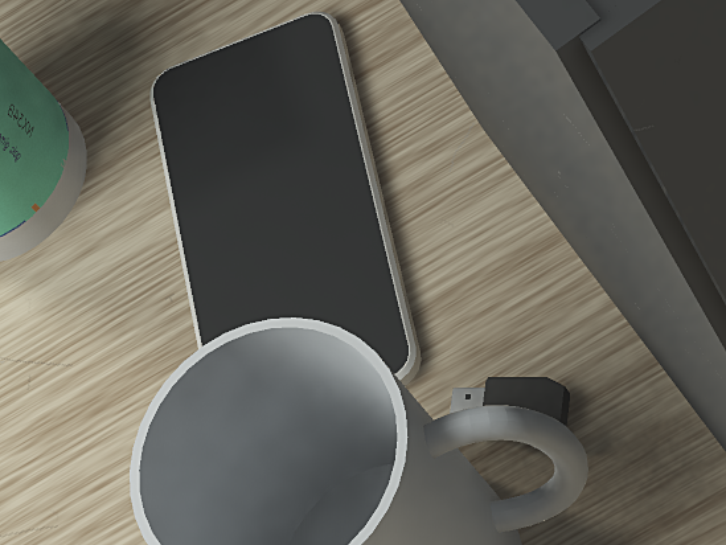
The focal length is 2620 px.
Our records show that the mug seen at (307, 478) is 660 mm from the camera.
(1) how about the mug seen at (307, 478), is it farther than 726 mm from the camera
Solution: no
